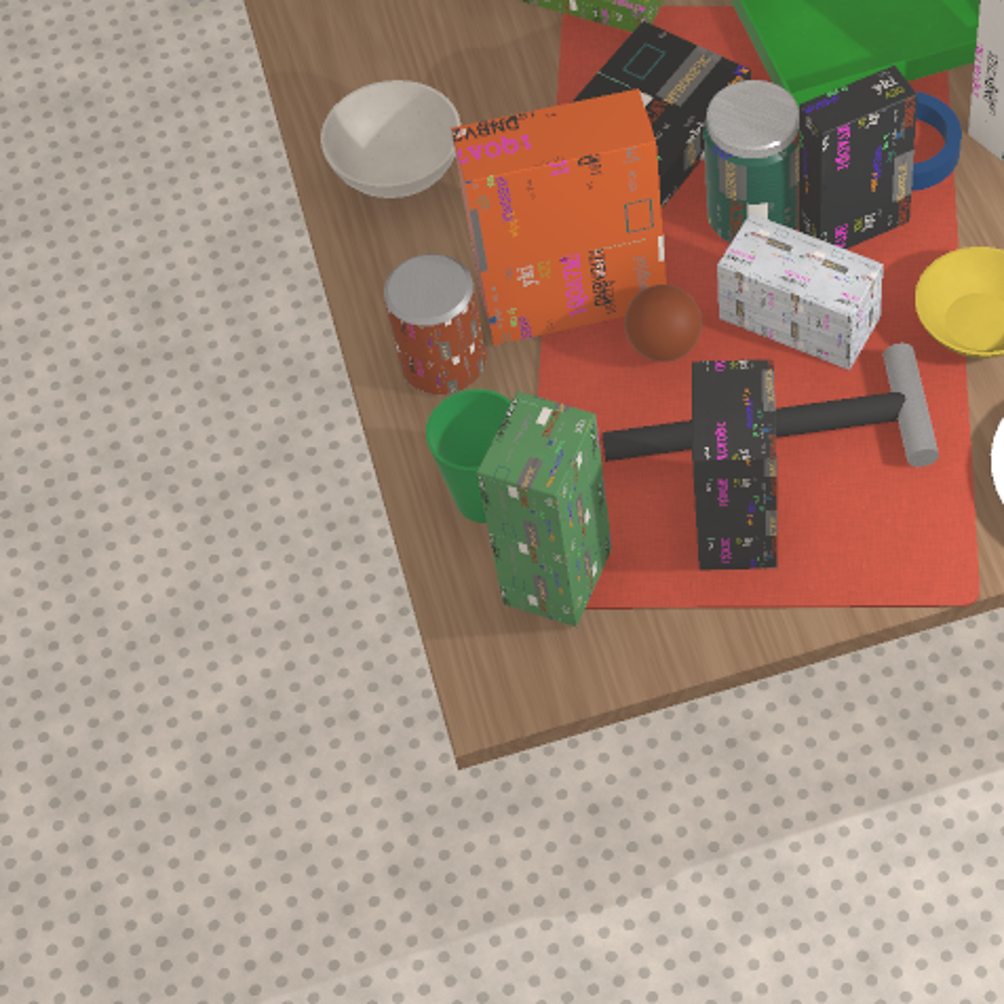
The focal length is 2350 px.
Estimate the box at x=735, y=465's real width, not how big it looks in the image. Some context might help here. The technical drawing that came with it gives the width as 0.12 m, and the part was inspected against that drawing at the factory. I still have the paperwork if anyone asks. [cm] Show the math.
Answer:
True size ≈ 12.0 cm (from the question)
So the width is 12.0 cm.
